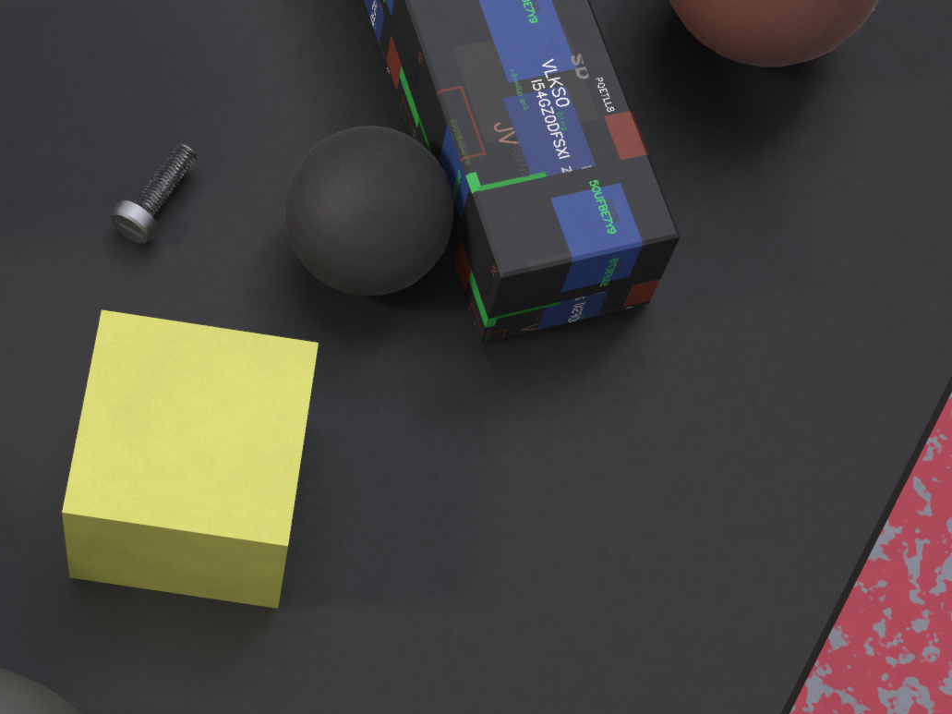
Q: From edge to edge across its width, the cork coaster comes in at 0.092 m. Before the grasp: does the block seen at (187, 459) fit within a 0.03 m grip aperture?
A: No
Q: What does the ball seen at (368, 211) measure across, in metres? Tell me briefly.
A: Width-wise, the ball seen at (368, 211) comes in at 0.039 m.
